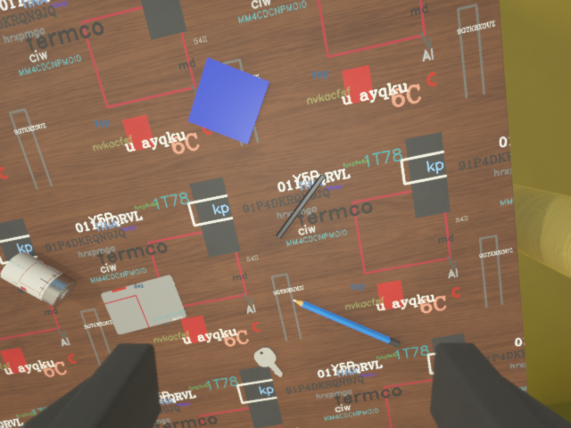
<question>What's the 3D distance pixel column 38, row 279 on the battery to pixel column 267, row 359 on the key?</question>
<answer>Looks like 10.2 inches.</answer>
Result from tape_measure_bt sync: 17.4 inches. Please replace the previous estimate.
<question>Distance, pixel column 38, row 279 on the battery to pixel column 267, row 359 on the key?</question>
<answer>I get 17.4 inches.</answer>
